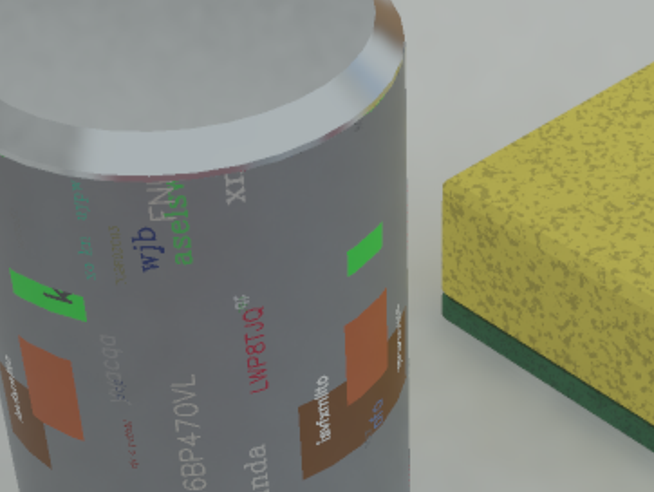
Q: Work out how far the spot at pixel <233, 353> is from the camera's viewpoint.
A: 24.3 cm
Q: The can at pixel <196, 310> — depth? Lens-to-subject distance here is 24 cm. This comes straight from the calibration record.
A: 24 cm
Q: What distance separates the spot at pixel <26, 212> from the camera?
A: 23.7 cm
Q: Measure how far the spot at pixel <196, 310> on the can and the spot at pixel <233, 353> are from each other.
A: 1 cm
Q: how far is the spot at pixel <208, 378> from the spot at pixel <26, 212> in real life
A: 3.5 cm
